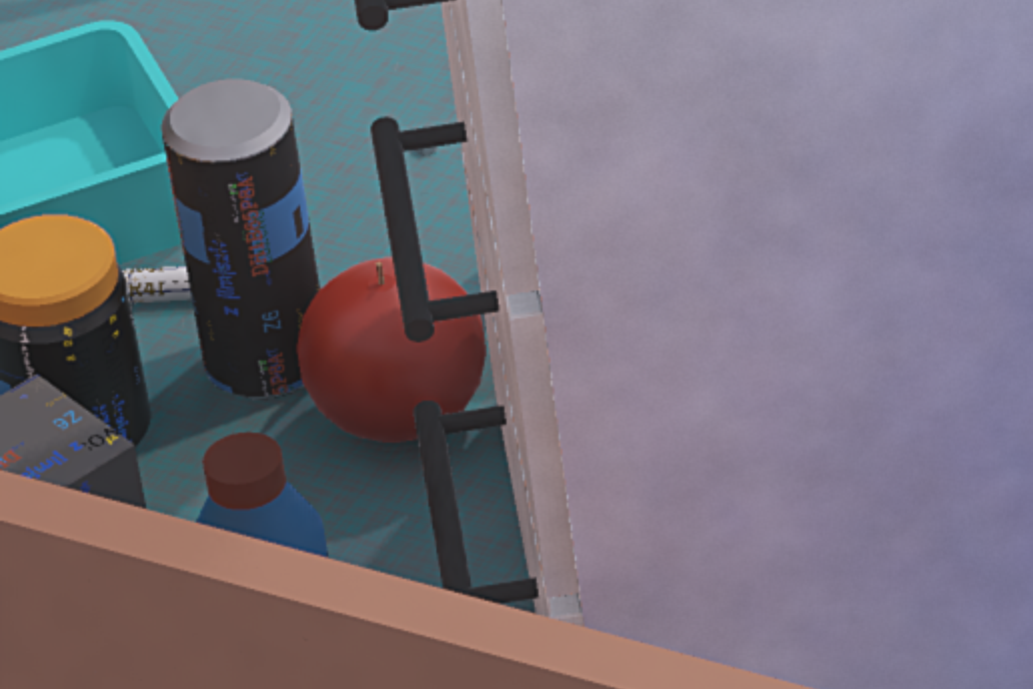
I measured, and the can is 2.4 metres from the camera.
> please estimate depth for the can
2.4 metres
